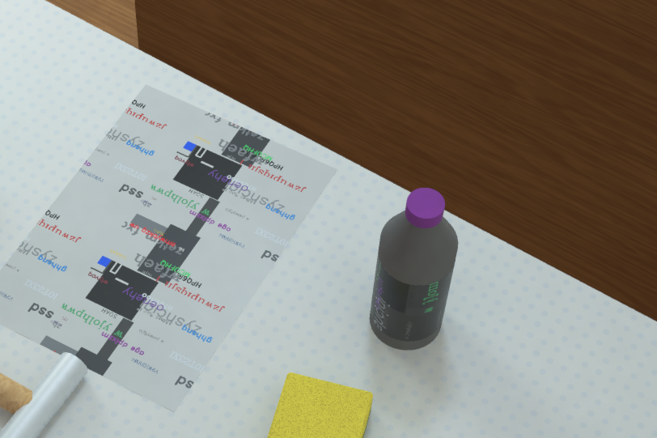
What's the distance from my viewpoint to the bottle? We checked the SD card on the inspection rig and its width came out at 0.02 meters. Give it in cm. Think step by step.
Real span: about 6.2 cm
Edge pixels: (376, 263), (451, 274)
Apparent span = sqrt((451 - 376)^2 + (274 - 263)^2) = 76 px
Focal length: about 1510 px
Distance = focal length * real span / apparent span = 1510 * 6.2 / 76 = 123.2 cm
